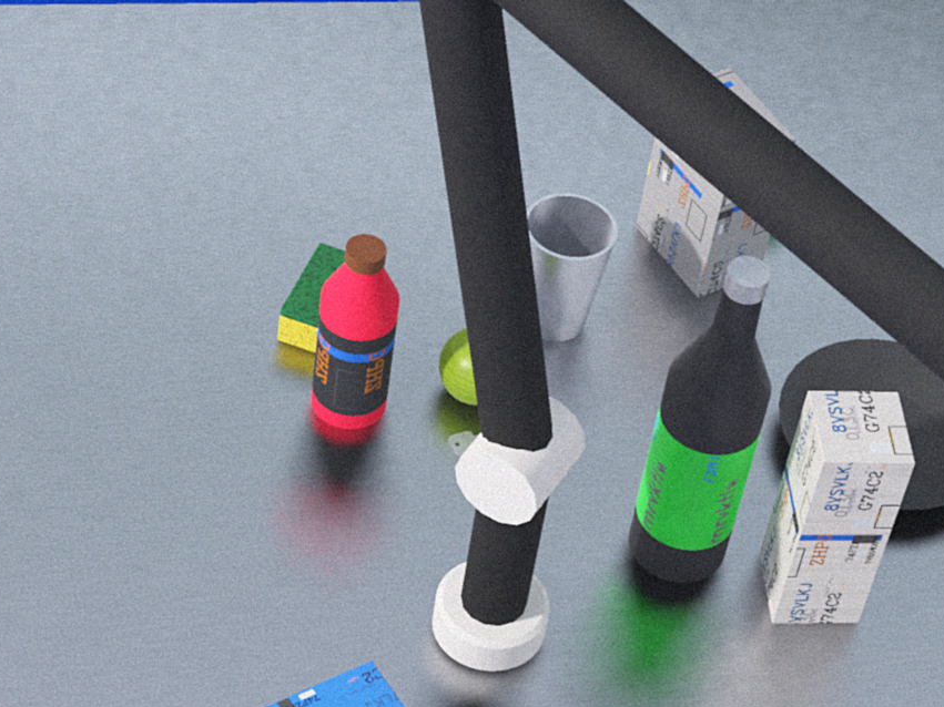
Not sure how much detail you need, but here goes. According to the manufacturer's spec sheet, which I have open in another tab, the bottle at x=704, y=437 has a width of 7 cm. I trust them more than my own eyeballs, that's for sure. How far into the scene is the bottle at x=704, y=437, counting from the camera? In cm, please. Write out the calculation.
Real size ≈ 7.0 cm (from the question)
Edge pixels: (660, 406), (760, 431)
Size in the image = √((760 - 660)² + (431 - 406)²) = 103 px
Focal length ≈ 2710 px
Distance = focal length × real size / size in the image = 2710 × 7.0 / 103 = 184.2 cm
